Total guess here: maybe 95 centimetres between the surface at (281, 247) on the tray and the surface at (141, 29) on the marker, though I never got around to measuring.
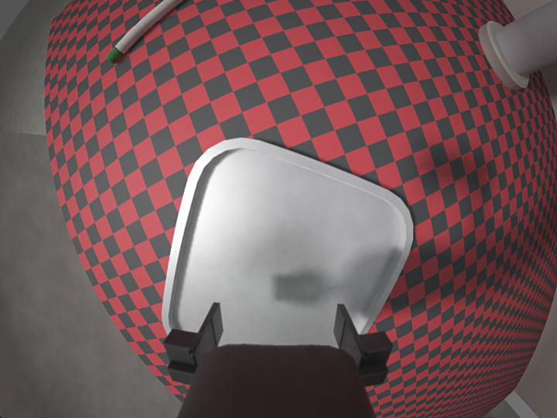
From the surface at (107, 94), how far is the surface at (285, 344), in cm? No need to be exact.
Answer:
Around 27 centimetres.
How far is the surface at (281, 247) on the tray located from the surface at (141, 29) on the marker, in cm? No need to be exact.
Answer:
Around 22 centimetres.
